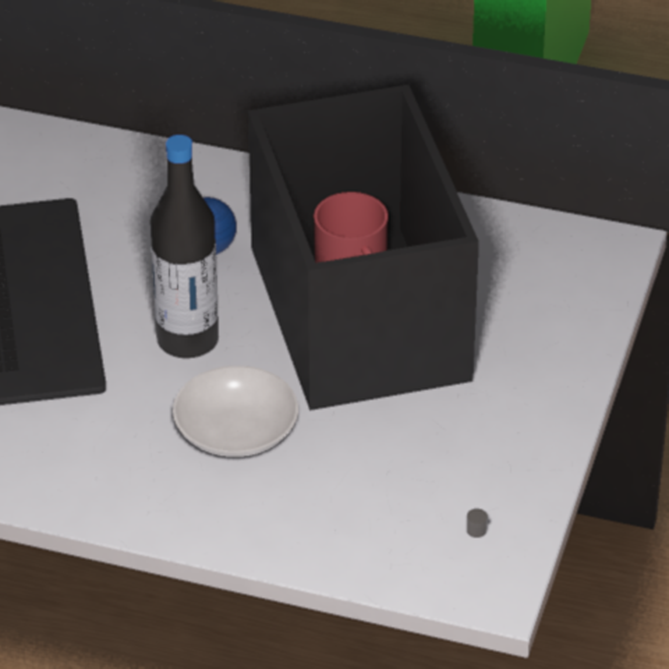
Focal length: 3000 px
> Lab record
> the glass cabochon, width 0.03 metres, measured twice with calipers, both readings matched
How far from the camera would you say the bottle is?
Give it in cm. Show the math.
Actual size ≈ 7.3 cm
Opposite edges: (152, 247), (215, 245)
Size in the image = √((215 - 152)² + (247 - 245)²) = 63 px
Distance = focal length × actual size / size in the image = 3000 × 7.3 / 63 = 347.6 cm
